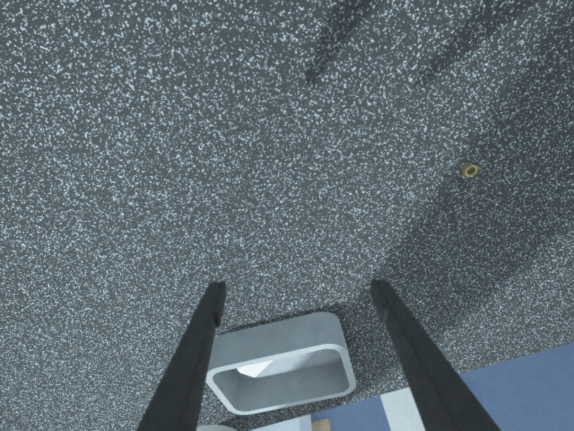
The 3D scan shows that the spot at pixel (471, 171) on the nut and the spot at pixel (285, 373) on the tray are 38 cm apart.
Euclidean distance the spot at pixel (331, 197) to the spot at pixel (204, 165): 13 cm
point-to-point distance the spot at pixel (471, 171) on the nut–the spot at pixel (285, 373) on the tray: 38 cm
